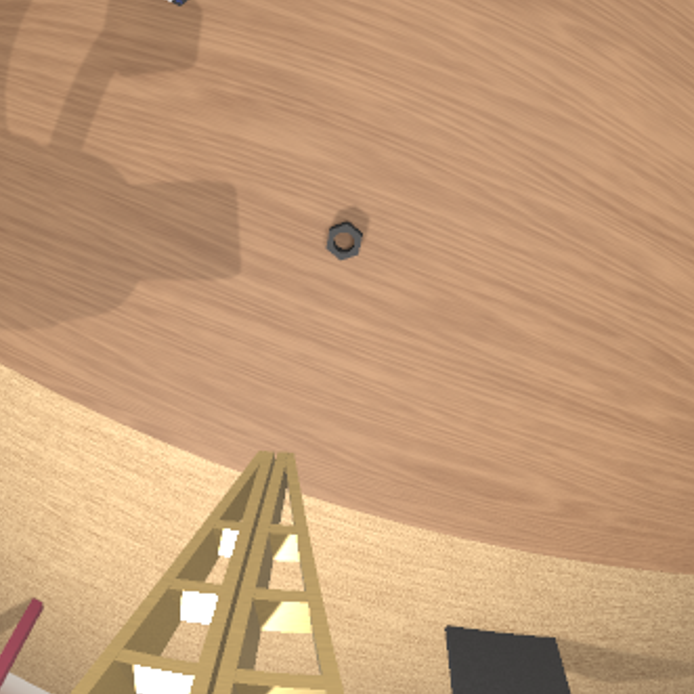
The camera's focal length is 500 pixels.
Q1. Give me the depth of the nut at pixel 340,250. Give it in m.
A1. around 0.386 m

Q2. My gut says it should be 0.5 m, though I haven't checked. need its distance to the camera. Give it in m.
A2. around 0.386 m

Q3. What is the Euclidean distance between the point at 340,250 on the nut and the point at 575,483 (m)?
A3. around 0.354 m

